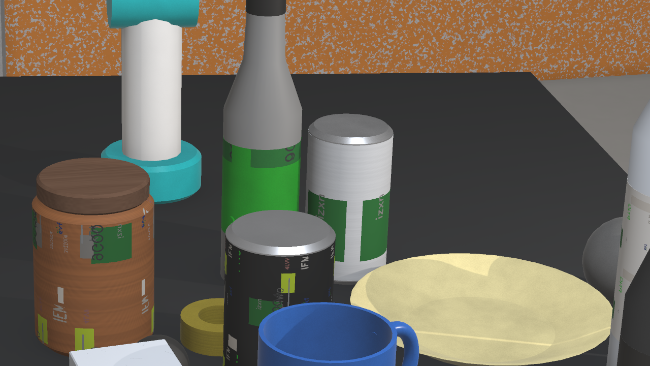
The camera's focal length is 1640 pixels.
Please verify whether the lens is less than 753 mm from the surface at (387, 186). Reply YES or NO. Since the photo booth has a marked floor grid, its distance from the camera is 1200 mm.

NO.

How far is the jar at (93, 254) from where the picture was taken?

~1050 mm.

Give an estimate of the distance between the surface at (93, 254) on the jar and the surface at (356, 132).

~232 mm.

